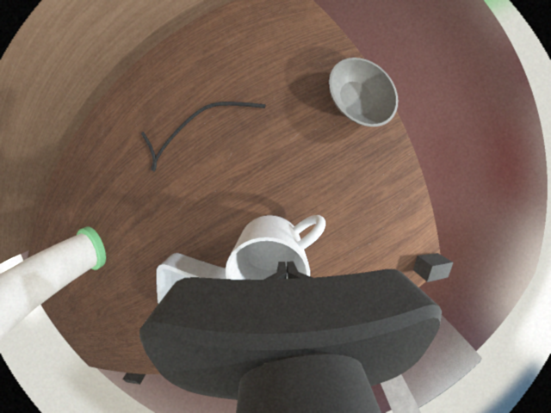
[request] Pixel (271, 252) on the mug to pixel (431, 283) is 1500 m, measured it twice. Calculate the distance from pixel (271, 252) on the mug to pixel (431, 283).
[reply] Roughly 1491 mm. The 1500 m figure must have the wrong number or unit.
